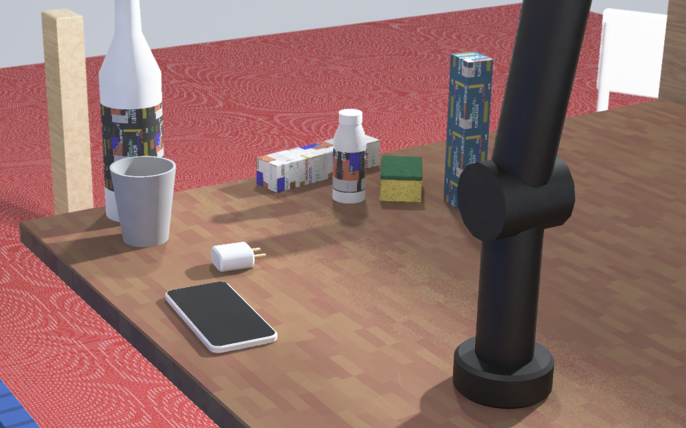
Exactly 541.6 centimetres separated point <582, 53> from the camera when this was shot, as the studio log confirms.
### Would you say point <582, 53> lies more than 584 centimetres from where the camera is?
nope

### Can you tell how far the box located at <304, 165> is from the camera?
146 centimetres

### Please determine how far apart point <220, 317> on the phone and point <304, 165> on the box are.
37.7 centimetres

